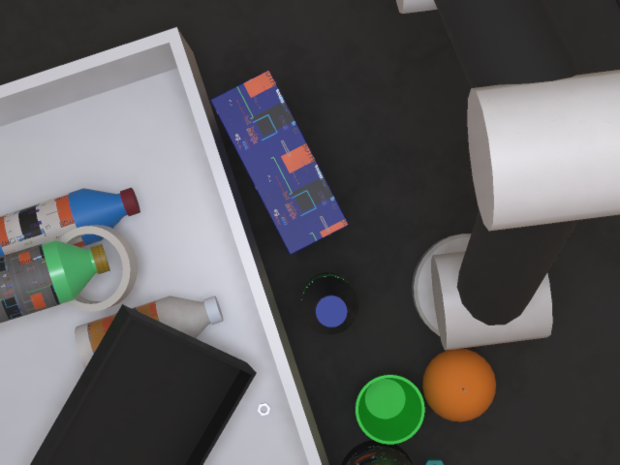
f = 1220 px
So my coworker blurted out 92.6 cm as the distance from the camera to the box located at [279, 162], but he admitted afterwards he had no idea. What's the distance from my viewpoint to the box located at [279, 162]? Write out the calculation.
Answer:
True span ≈ 16.7 cm
Edges: (239, 84), (319, 239)
Span in the image = √((319 − 239)² + (239 − 84)²) = 174 px
Distance from the camera = focal length × true span / span in the image = 1220 × 16.7 / 174 = 117.1 cm
